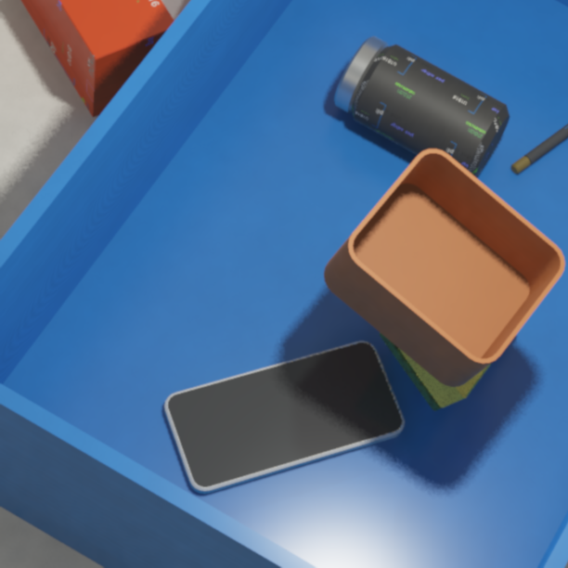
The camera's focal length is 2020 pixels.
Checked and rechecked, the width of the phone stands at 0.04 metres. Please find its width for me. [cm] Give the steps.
True size ≈ 4.0 cm (your figure)
There's nothing to calculate: the width is 4.0 cm.
